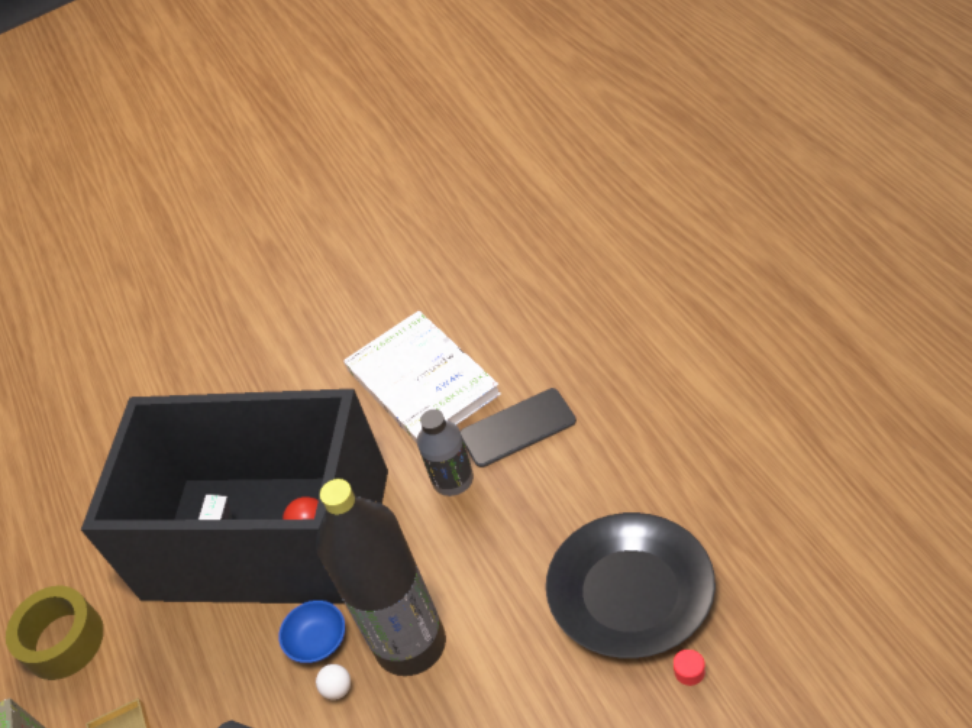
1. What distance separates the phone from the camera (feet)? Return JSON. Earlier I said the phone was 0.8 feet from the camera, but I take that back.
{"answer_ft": 4.8}
